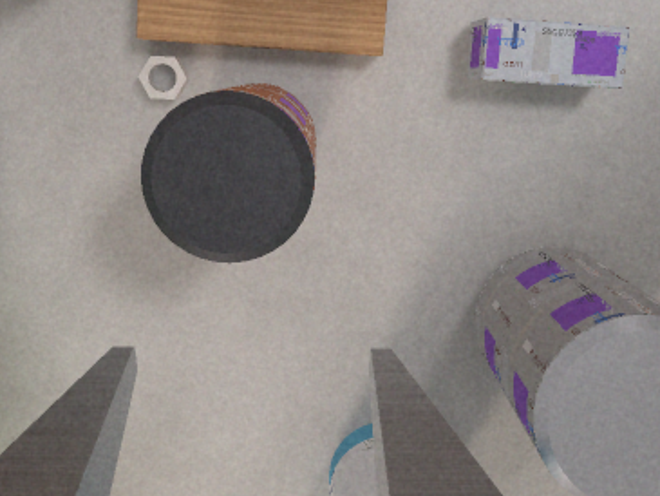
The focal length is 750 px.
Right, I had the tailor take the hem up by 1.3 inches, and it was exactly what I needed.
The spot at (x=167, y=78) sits 13.7 inches from the camera.
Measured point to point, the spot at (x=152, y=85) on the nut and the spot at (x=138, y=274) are 3.6 inches apart.
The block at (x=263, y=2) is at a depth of 12.5 inches.
